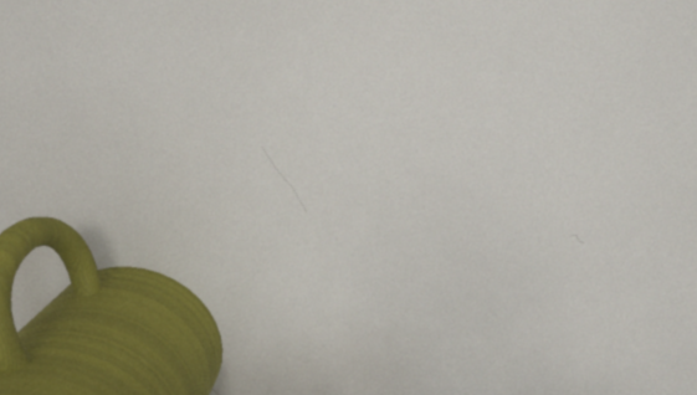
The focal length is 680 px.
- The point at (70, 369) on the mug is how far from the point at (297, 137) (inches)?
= 4.4
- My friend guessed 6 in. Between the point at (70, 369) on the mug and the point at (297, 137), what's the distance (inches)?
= 4.4
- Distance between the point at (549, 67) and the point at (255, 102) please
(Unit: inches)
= 4.3
